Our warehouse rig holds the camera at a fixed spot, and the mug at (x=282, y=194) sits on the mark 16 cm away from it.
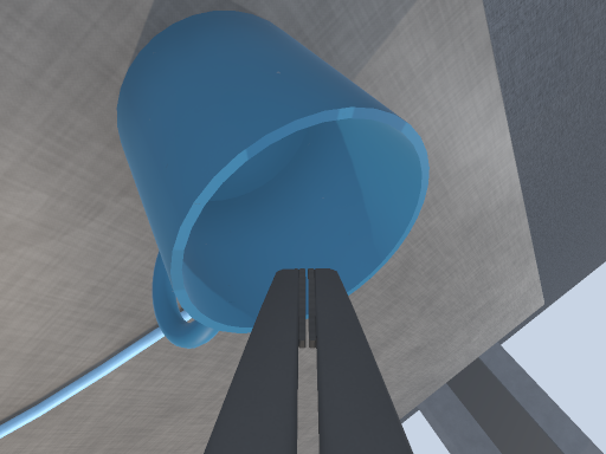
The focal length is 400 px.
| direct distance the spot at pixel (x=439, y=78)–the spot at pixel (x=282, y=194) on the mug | 9 cm |
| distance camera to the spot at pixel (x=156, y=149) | 9 cm |
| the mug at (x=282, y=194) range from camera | 16 cm |
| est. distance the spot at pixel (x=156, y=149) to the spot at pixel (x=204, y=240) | 5 cm |
